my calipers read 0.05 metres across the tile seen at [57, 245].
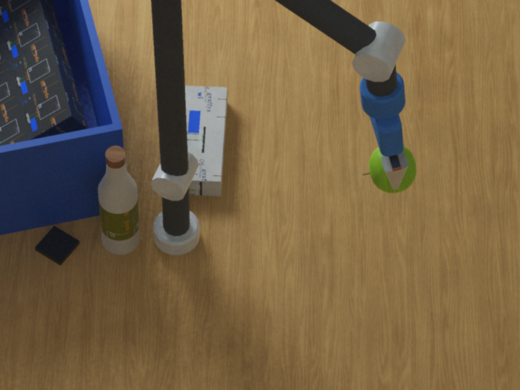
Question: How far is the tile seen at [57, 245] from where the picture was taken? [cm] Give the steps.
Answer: True size = 5.0 cm (your figure)
Opposite edges: (44, 237), (70, 253)
Size in the image = sqrt((70 - 44)^2 + (253 - 237)^2) = 31 px
Focal length: about 2430 px
Distance from the camera = focal length * true size / size in the image = 2430 * 5.0 / 31 = 391.9 cm
